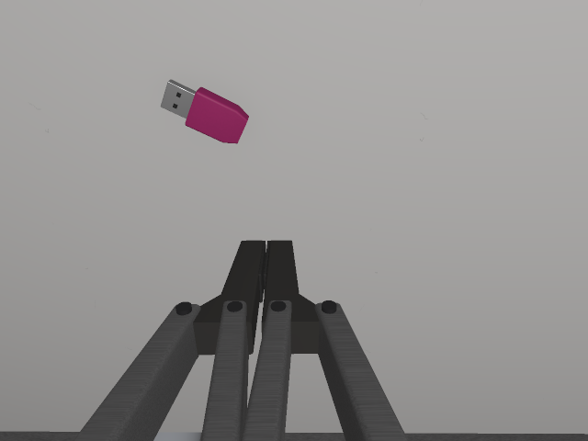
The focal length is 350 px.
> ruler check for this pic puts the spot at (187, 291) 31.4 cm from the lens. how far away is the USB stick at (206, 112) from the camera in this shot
21 cm
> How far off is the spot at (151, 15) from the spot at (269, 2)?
6.6 cm
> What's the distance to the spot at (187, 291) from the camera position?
31.4 cm
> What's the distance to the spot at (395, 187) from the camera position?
25.5 cm
